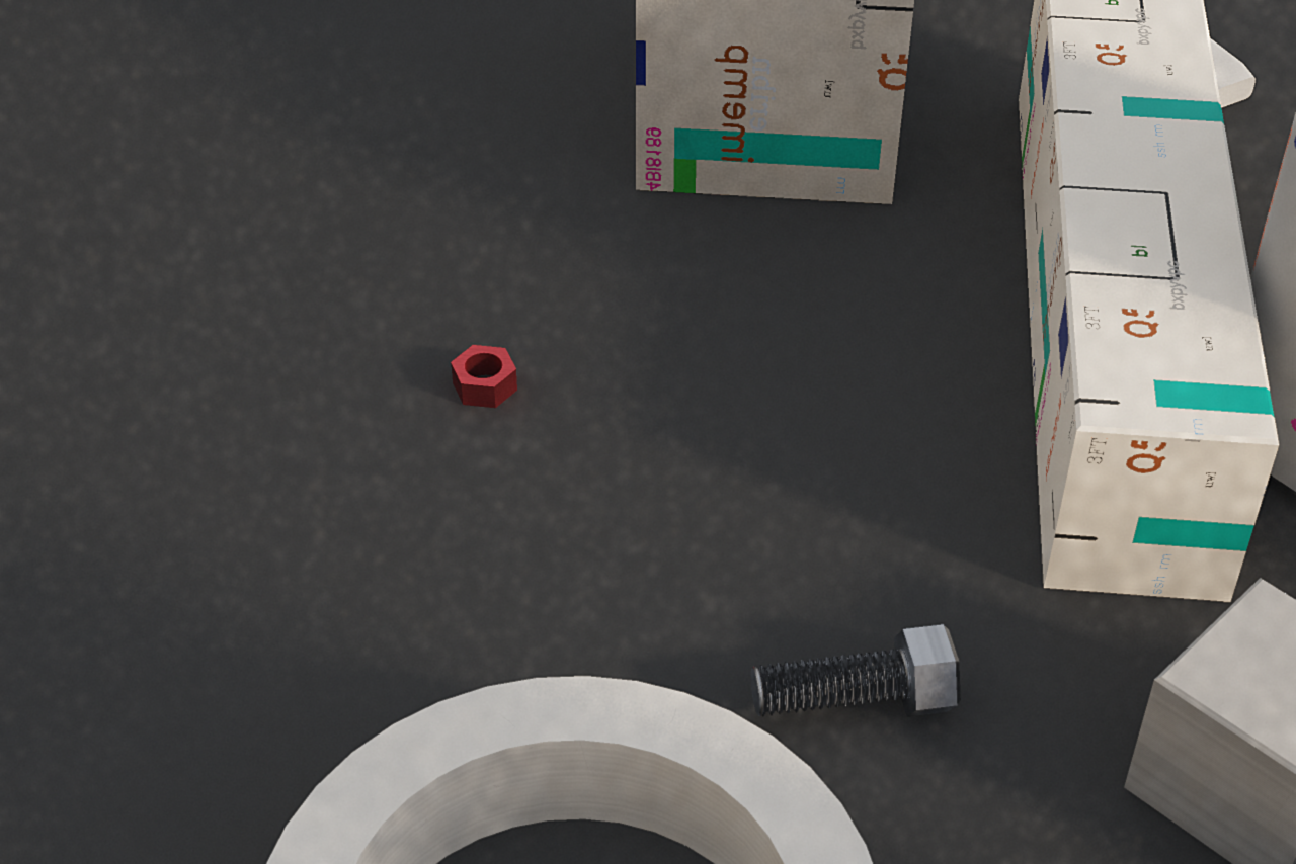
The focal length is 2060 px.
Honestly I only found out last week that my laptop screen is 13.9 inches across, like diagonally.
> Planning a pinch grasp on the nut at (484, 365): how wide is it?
around 0.5 inches
